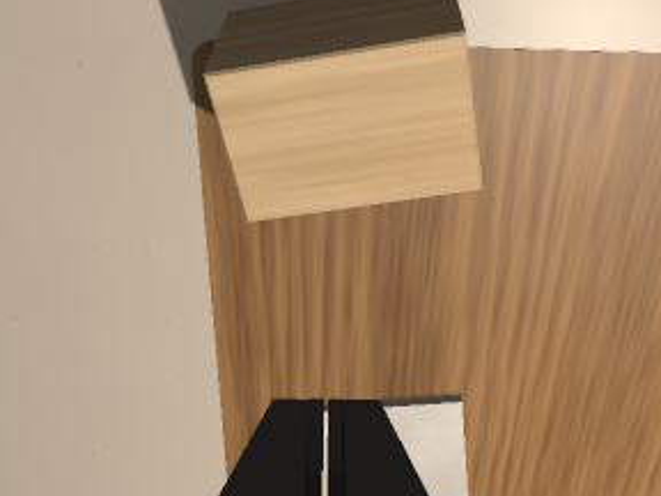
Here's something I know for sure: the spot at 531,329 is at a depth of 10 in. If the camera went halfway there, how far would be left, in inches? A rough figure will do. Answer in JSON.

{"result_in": 5}

